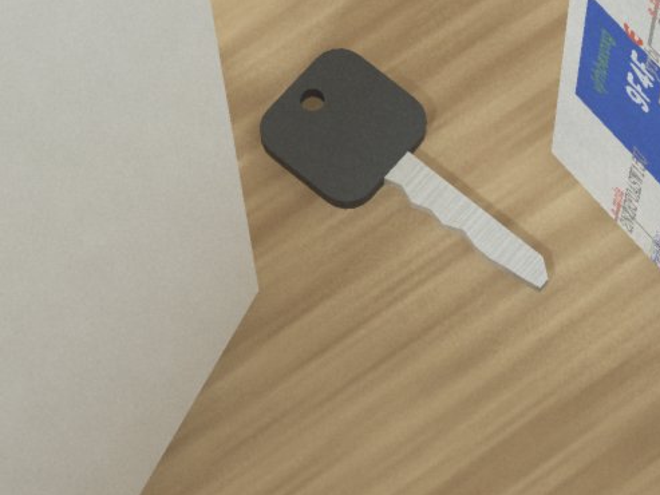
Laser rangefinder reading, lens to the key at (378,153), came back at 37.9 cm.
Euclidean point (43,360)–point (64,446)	2.7 cm
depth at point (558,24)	38.9 cm
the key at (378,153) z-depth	37.9 cm
